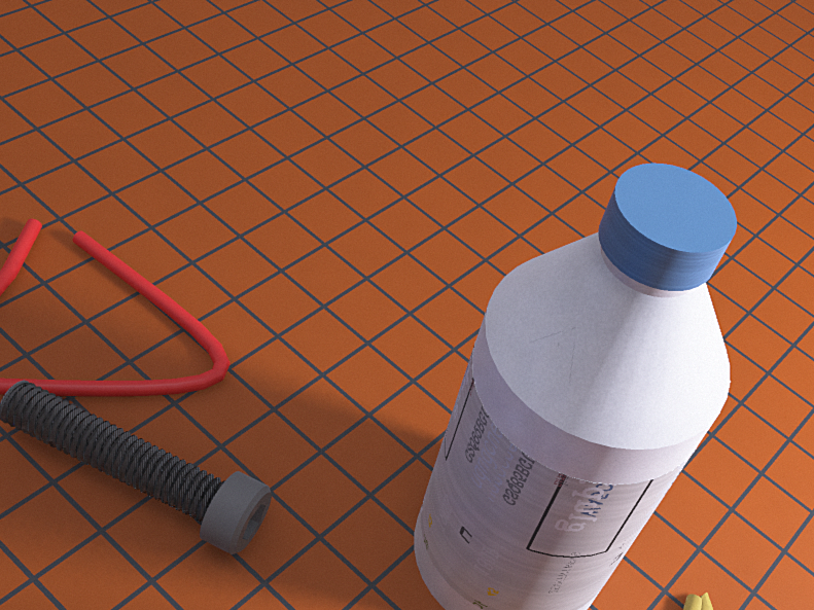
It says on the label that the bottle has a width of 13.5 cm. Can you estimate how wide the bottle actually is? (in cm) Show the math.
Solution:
Real size = 13.5 cm (from the question)
No estimate is needed, so the answer is 13.5 cm.
